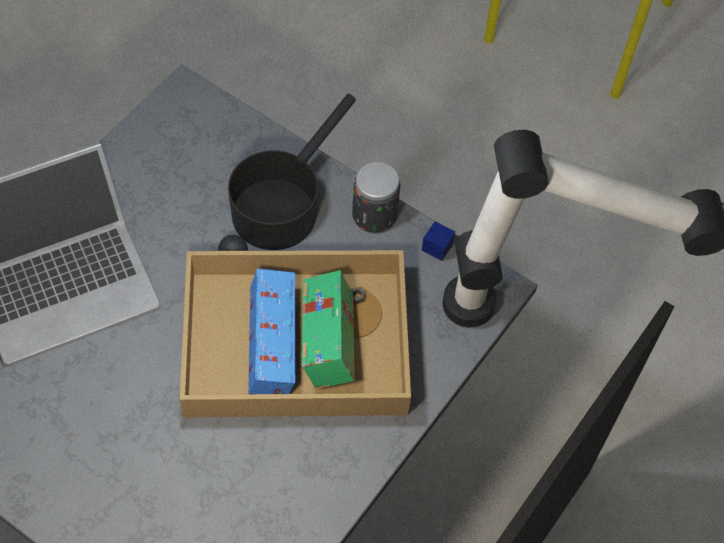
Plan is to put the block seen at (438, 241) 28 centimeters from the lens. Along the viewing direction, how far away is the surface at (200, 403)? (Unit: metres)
Its depth is about 2.24 m.
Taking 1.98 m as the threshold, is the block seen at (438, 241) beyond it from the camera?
yes
